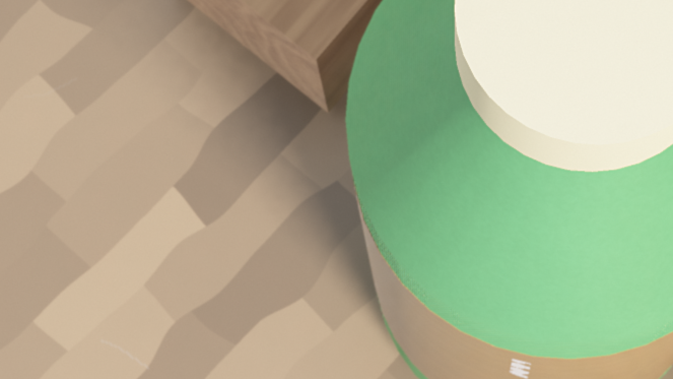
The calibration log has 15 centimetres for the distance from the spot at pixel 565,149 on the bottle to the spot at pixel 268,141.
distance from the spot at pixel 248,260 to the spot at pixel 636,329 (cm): 12
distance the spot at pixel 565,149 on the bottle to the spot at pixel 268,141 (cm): 15
